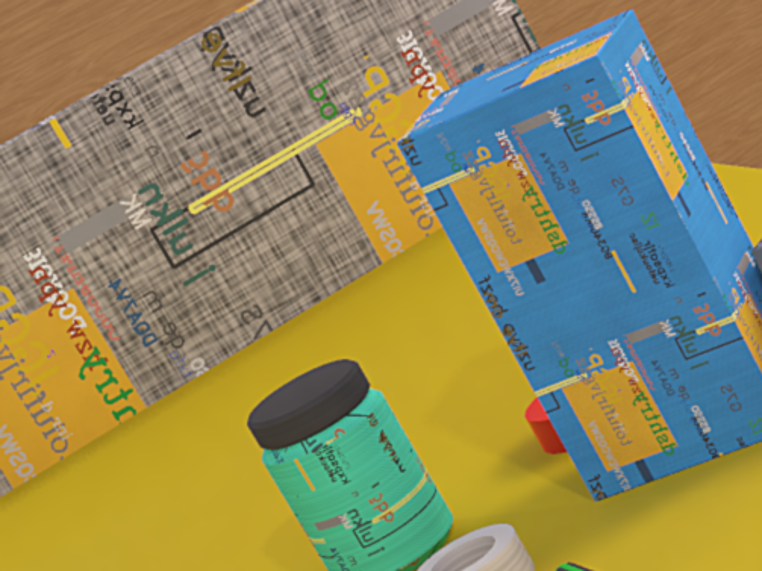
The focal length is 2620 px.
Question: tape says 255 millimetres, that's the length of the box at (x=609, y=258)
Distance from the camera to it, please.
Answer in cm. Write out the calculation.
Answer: Real size = 25.5 cm (given)
Opposite edges: (508, 64), (710, 459)
Size in pixels = √((710 − 508)² + (459 − 64)²) = 444 px
Distance = focal length × real size ÷ size in pixels = 2620 × 25.5 ÷ 444 = 150.5 cm
